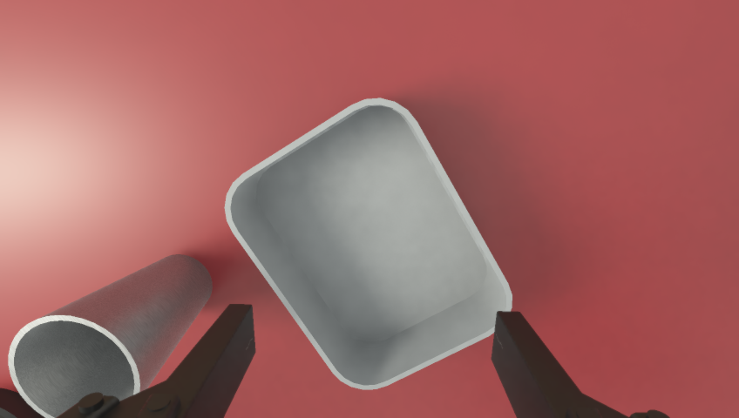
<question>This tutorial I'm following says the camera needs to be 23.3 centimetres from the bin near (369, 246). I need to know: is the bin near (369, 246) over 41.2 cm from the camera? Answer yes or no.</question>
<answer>No</answer>
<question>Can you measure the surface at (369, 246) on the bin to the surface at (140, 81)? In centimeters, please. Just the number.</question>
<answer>19.8</answer>
